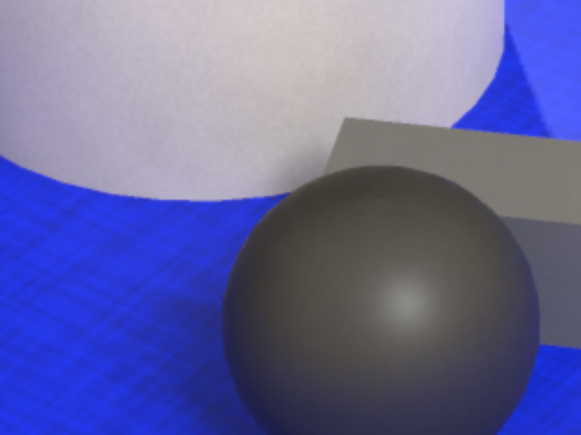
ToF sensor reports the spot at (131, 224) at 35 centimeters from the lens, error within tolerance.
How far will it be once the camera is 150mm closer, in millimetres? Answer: 200mm
